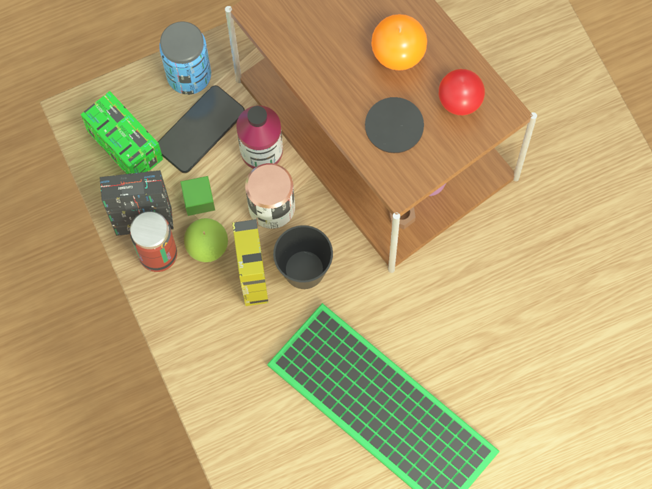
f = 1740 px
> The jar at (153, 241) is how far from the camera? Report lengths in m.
Around 2.62 m.
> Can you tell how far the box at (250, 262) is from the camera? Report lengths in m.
It's about 2.58 m away.
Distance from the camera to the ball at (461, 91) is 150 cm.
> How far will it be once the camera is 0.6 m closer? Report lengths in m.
It works out to 0.9 m.
